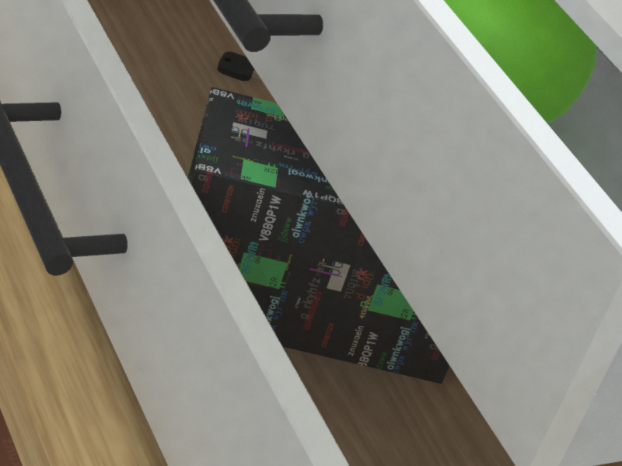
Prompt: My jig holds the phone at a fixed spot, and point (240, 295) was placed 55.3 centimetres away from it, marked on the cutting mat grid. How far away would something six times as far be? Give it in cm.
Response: 331.8

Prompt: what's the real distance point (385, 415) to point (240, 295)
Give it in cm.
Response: 13

